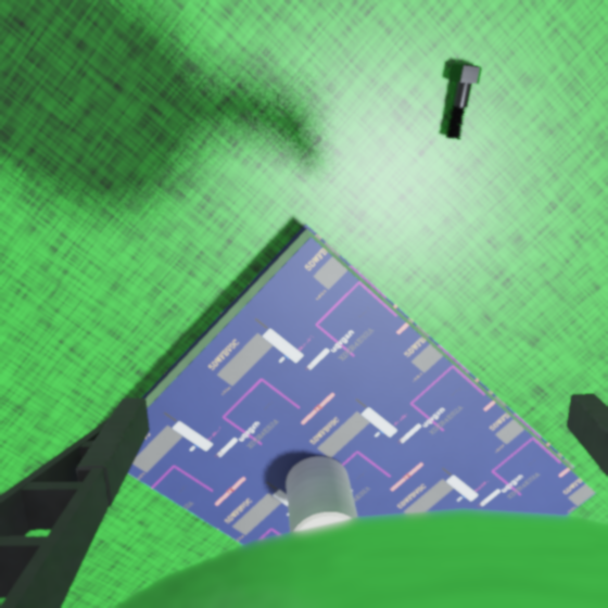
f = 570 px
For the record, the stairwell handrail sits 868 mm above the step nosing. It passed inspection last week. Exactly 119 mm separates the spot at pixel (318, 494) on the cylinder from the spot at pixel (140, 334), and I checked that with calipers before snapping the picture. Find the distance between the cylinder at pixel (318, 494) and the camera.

Depth: 273 mm.

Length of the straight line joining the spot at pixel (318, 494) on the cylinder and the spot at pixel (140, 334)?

It comes to 119 mm.

